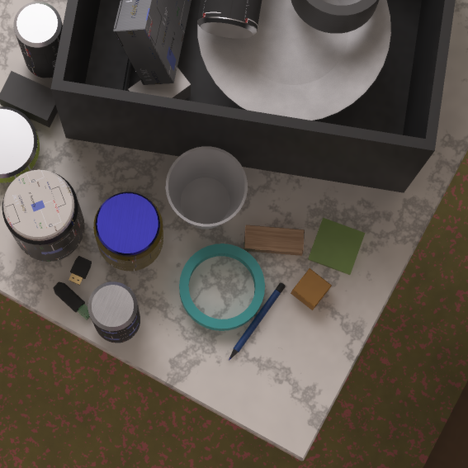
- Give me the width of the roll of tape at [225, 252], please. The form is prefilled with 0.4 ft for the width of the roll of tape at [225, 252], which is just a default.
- roughly 0.3 ft
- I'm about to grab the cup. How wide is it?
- roughly 0.3 ft
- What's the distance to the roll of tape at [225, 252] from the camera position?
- roughly 5.7 ft
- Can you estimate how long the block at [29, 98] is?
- roughly 0.2 ft
